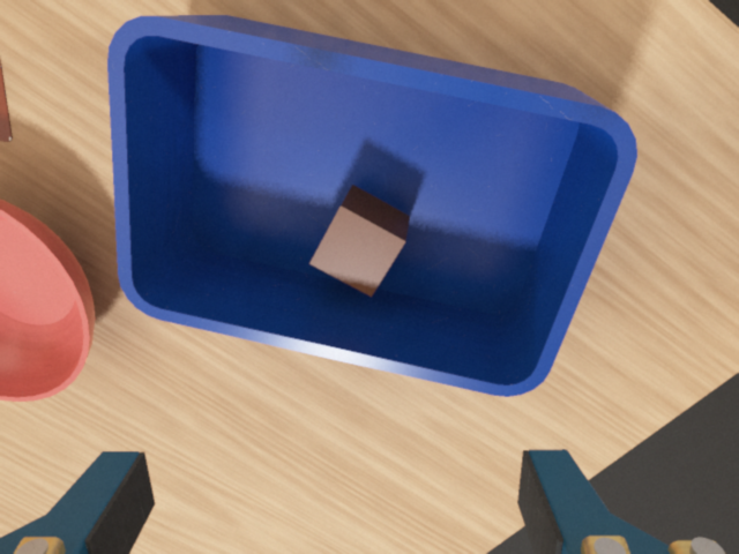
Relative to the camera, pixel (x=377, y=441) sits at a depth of 32 centimetres.
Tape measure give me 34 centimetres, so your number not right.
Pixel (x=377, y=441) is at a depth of 34 centimetres.
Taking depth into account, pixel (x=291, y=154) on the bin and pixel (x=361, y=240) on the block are 6 centimetres apart.
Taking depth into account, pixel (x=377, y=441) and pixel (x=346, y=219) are 17 centimetres apart.
